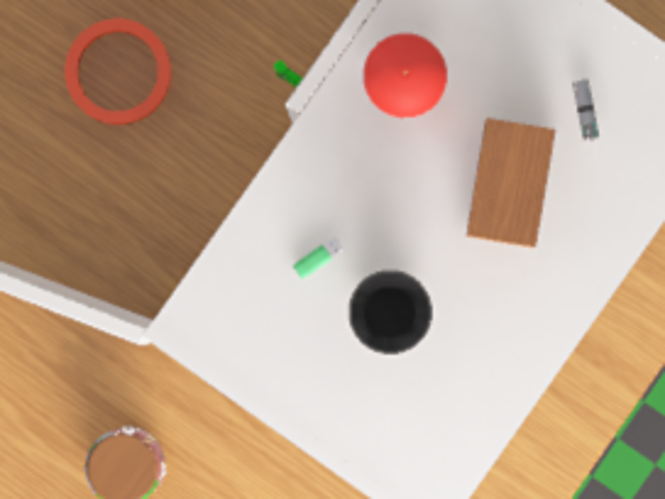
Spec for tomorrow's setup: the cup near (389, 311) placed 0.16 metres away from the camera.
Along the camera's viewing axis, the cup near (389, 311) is 3.63 metres out.
